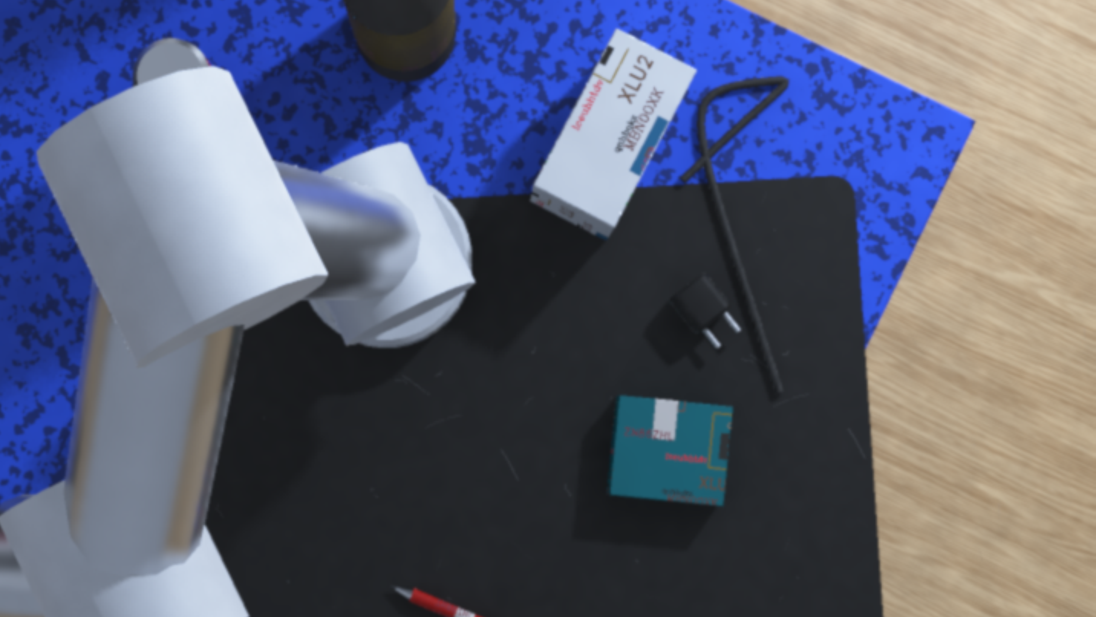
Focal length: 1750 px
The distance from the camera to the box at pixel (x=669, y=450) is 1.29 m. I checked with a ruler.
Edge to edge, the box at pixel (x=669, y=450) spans 0.09 m.
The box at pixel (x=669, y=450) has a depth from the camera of 1.29 m.
